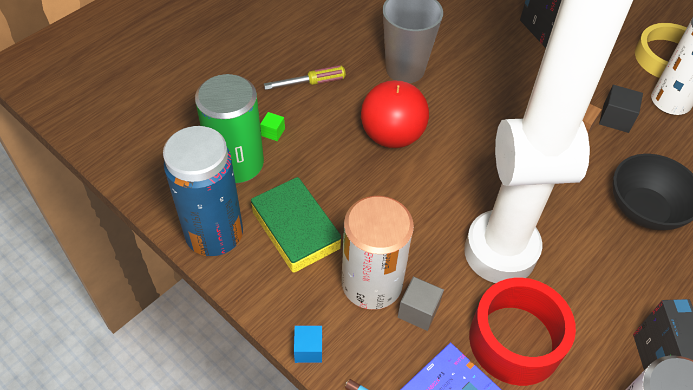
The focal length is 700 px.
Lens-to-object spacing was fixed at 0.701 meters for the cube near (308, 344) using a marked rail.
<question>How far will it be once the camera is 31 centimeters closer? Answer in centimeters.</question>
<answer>39.1</answer>
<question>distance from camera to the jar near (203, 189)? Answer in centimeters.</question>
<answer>68.3</answer>
